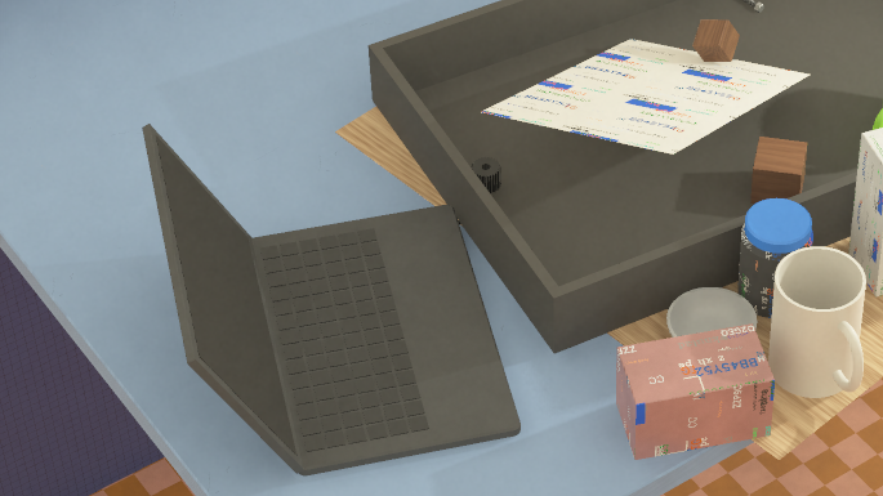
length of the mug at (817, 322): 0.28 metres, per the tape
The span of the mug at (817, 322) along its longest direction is 0.28 metres.
